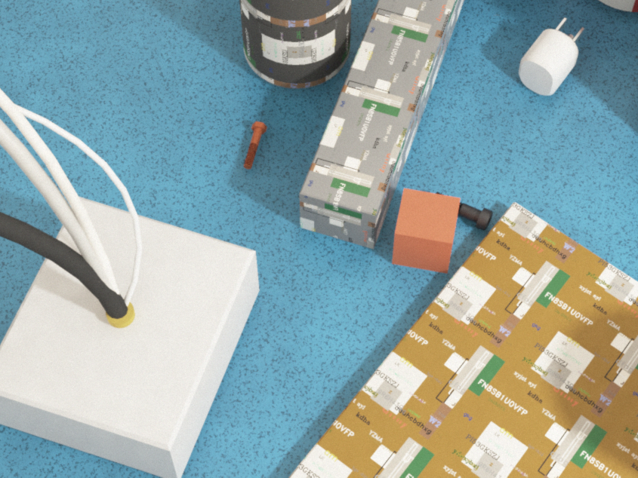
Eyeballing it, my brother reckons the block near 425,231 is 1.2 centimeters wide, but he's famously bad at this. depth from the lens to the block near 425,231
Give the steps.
Actual size ≈ 3.1 cm
Edge pixels: (396, 225), (453, 235)
Size in the image = sqrt((453 - 396)^2 + (235 - 225)^2) = 58 px
Focal length ≈ 1370 px
Depth = focal length * actual size / size in the image = 1370 * 3.1 / 58 = 73.2 cm
